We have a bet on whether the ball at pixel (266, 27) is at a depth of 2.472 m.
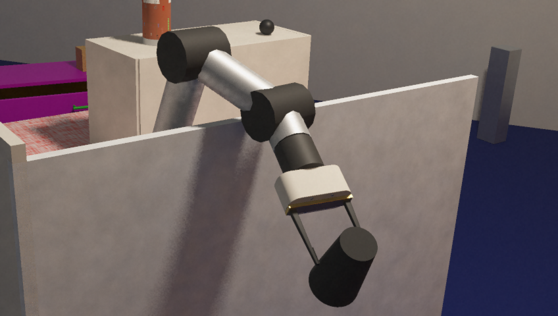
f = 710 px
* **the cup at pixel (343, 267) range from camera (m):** 0.961
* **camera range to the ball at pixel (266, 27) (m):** 1.824
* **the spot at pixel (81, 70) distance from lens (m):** 3.02
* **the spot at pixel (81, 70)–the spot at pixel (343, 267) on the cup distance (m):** 2.315
